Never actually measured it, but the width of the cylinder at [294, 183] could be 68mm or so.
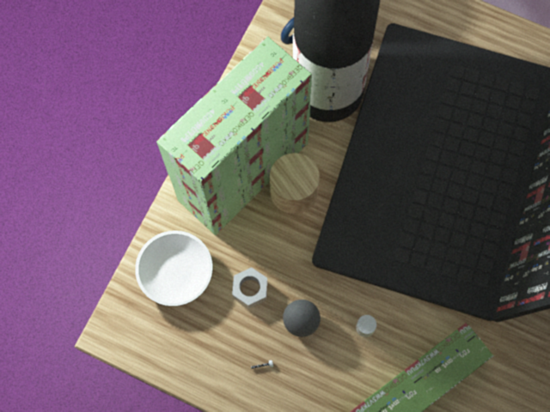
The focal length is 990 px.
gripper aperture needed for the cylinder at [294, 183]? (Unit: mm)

55

